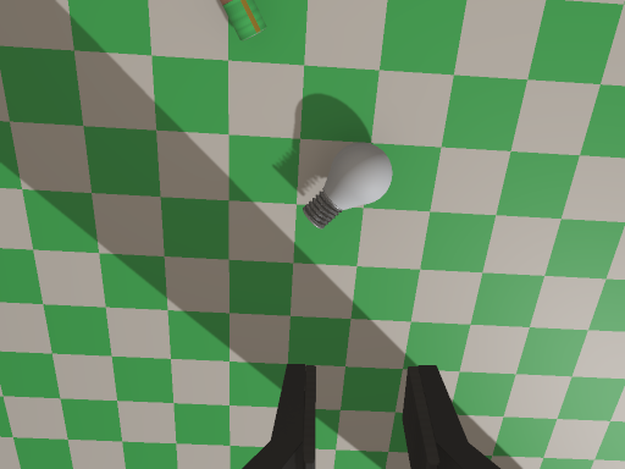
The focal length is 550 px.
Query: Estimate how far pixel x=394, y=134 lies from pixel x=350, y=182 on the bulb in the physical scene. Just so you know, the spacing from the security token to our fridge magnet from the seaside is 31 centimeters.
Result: 3.1 centimeters
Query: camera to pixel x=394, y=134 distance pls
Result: 21.7 centimeters
